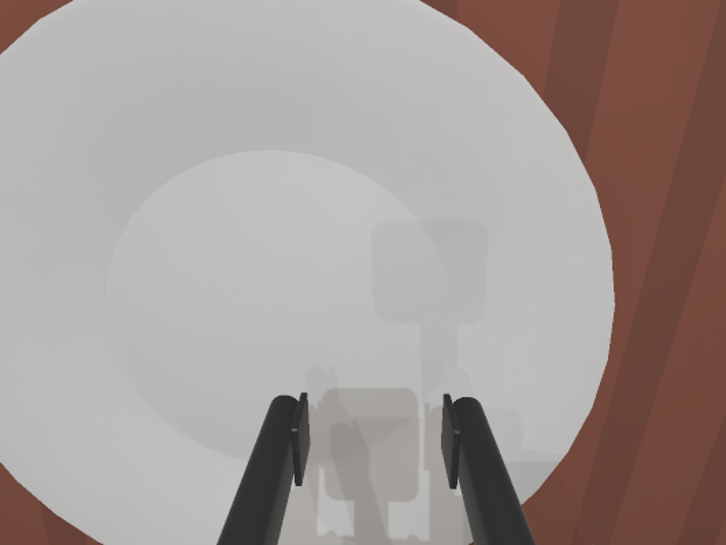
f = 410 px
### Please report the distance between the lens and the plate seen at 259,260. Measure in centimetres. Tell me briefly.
The depth is 15.7 cm.

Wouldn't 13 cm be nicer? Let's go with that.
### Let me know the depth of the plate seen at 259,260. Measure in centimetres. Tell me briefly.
15.7 cm from the camera.

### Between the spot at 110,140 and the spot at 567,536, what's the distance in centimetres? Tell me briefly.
Roughly 26.9 cm.

